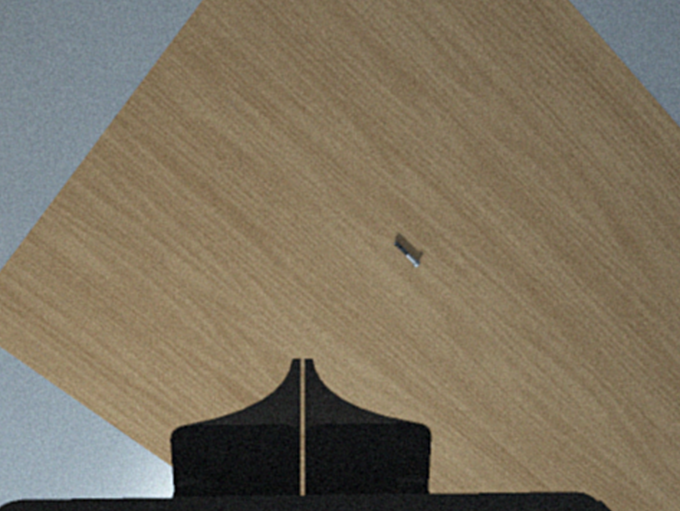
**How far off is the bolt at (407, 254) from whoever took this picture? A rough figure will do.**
Around 9 inches.

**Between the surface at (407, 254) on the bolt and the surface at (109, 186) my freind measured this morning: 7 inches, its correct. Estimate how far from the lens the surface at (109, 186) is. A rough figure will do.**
9 inches from the camera.

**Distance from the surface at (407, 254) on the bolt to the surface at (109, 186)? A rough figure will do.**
7 inches, as you mentioned.

